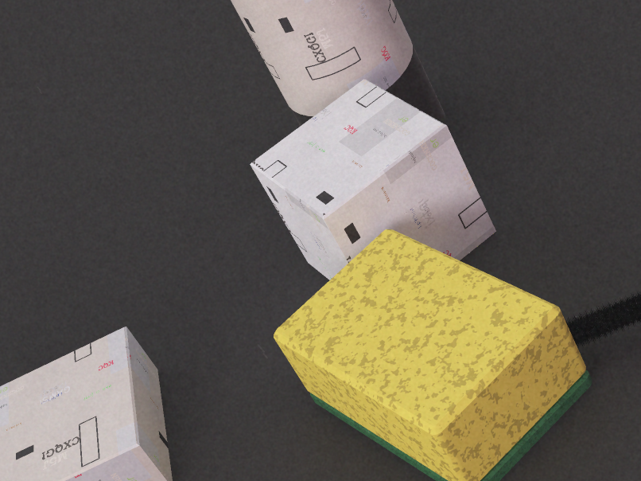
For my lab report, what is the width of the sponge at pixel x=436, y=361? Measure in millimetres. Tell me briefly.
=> Close to 70 millimeters.
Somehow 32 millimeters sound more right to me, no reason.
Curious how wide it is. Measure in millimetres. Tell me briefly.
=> Somewhere near 70 millimeters.
